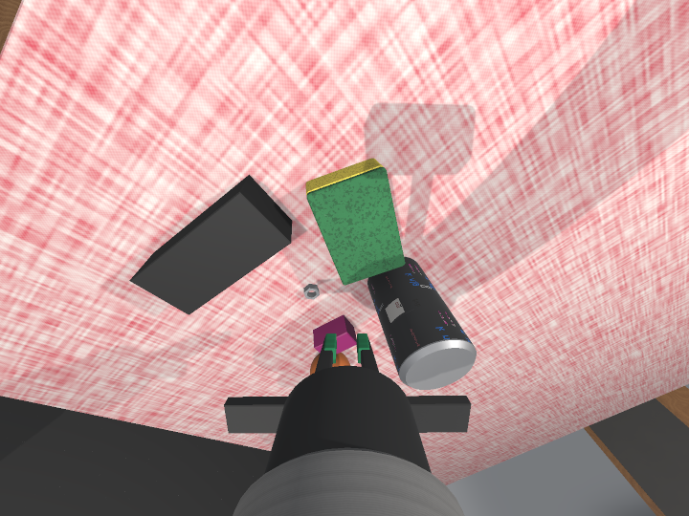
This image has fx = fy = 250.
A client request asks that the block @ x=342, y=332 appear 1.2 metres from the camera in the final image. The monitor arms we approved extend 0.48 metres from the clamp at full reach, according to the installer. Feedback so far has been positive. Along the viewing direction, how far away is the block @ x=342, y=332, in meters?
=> about 0.306 metres
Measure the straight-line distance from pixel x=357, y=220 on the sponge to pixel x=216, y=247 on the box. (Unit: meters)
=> about 0.115 metres
